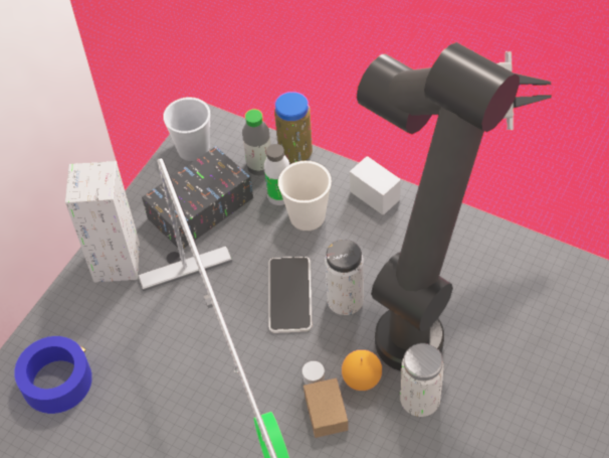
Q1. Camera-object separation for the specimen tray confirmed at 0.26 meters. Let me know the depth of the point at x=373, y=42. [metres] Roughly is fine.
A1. 3.2 meters.

